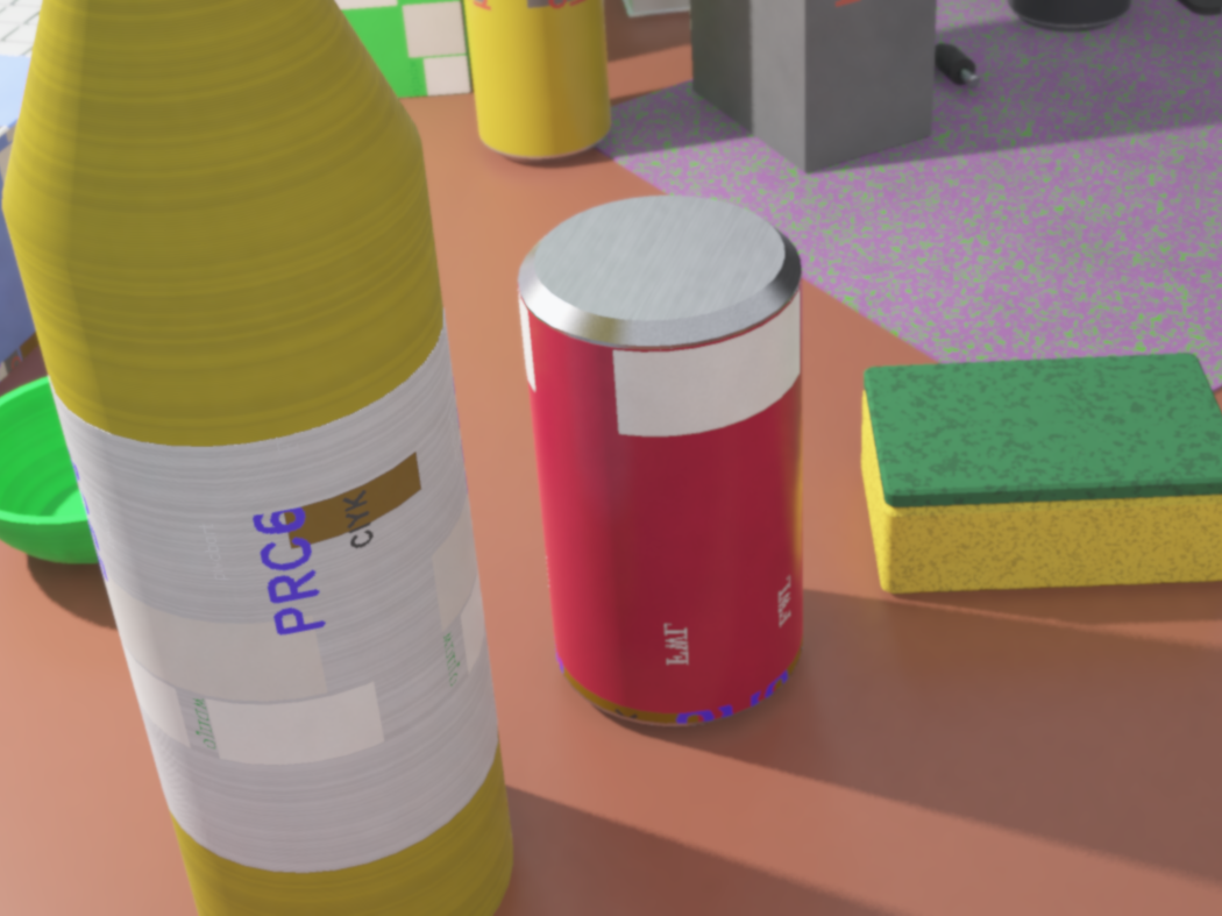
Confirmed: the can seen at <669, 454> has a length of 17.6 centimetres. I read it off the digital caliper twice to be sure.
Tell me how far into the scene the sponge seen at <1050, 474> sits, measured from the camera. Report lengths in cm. 67
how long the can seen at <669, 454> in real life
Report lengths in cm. 17.6
